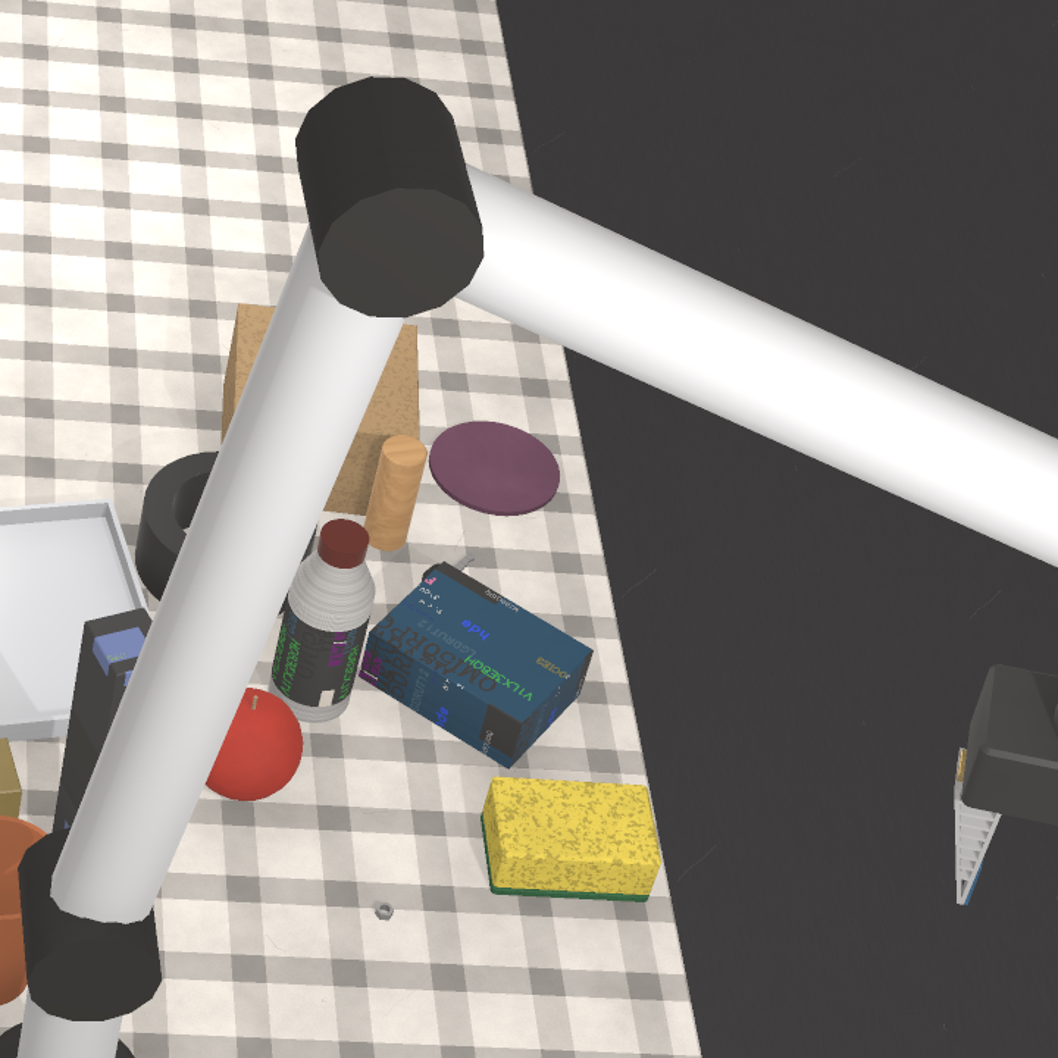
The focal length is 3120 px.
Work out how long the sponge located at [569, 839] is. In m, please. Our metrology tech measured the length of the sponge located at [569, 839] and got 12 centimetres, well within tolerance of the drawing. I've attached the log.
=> 0.12
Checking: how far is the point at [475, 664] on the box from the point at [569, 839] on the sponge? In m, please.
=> 0.16
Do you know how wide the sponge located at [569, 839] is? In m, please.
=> 0.08
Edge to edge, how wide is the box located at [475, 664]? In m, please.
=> 0.14
